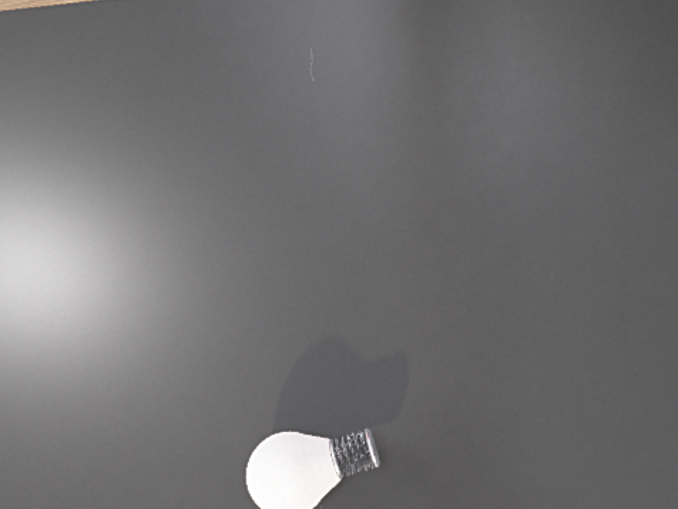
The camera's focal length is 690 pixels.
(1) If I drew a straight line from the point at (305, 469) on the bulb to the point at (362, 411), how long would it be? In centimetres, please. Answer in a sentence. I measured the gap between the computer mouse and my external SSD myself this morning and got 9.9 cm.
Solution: Between the point at (305, 469) on the bulb and the point at (362, 411), the distance is 3.6 cm.
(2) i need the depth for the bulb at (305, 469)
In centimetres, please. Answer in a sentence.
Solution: The bulb at (305, 469) sits 22.4 cm from the camera.
